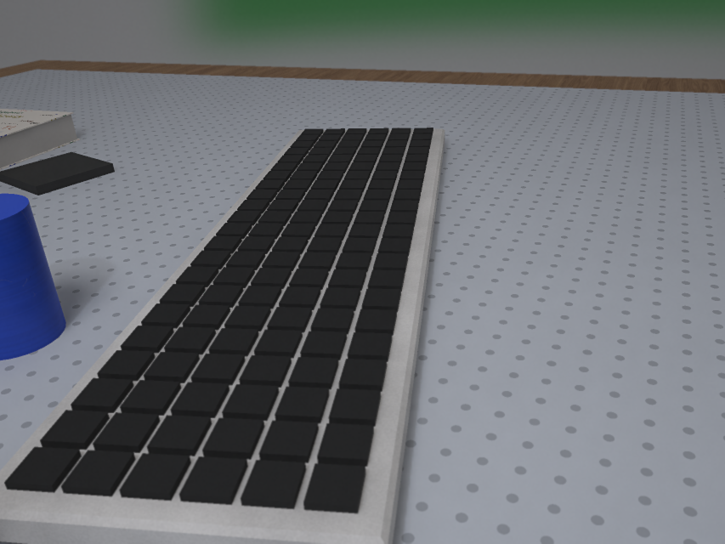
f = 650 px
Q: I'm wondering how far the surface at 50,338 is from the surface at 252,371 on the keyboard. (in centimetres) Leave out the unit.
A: 11.9
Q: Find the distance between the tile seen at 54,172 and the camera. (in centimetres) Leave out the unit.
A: 52.4
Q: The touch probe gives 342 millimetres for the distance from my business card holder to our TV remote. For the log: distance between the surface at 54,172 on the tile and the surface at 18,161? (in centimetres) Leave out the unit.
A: 8.3
